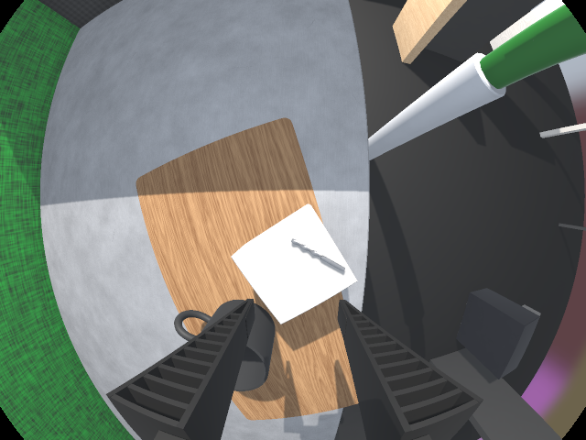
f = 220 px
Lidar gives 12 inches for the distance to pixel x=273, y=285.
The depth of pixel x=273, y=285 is 12 inches.
